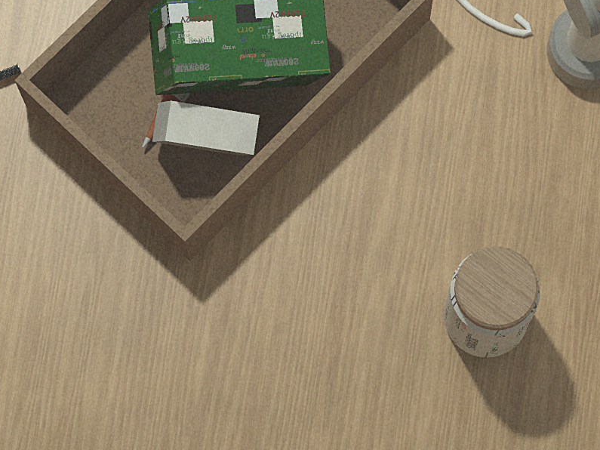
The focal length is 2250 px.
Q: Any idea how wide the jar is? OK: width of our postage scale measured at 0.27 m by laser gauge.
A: It's about 0.07 m across.
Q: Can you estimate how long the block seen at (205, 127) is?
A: Somewhere around 0.09 m.
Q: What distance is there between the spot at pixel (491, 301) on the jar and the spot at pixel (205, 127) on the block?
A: The distance is about 0.29 m.
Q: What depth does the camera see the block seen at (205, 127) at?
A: Estimated at 1.88 m.
